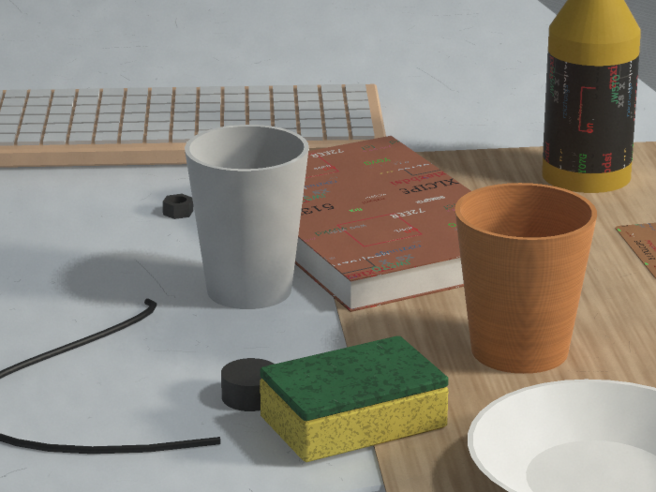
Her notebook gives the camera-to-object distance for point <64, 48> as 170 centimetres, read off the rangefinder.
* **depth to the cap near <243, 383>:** 113.1 centimetres
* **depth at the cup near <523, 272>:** 113.5 centimetres
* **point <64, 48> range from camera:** 170 centimetres
